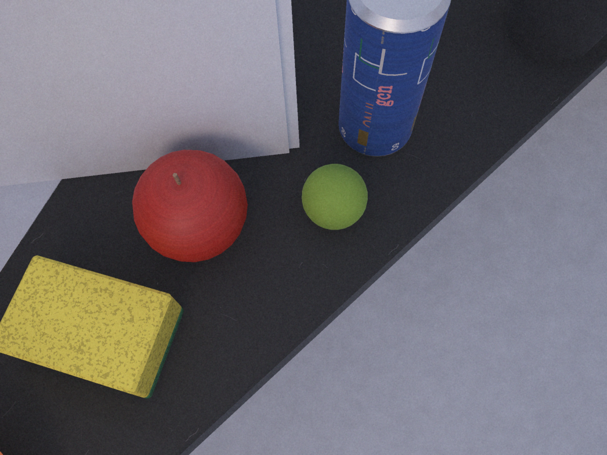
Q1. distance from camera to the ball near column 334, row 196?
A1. About 34.2 cm from the camera.

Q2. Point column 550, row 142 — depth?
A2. About 118.6 cm.

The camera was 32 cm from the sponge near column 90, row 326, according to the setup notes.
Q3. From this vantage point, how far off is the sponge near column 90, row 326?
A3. That's given as 32 cm.

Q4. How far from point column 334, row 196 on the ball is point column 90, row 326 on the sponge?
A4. It comes to 16.1 cm.

